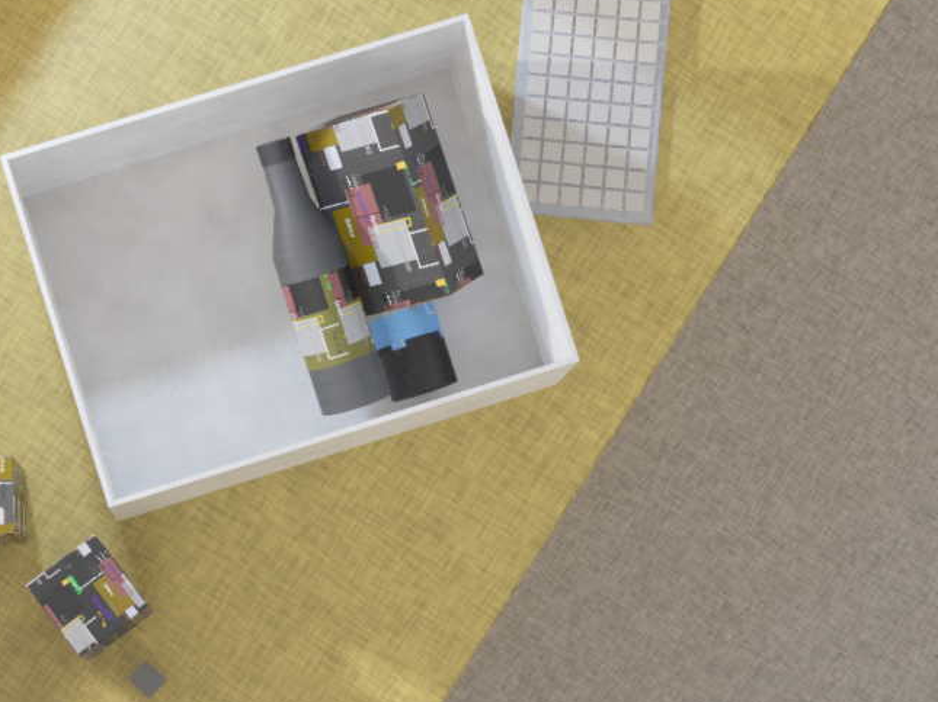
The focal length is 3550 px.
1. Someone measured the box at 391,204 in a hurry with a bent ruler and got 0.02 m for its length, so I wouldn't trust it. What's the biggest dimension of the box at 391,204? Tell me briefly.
Maybe 0.17 m.
